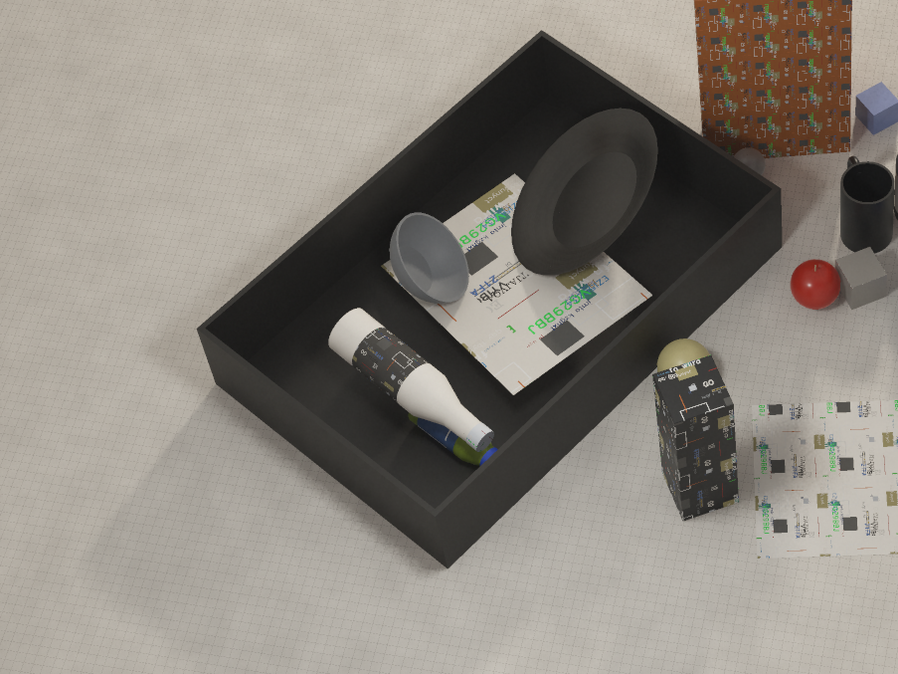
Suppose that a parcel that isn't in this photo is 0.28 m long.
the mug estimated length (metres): 0.11
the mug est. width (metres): 0.06
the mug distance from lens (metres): 3.17
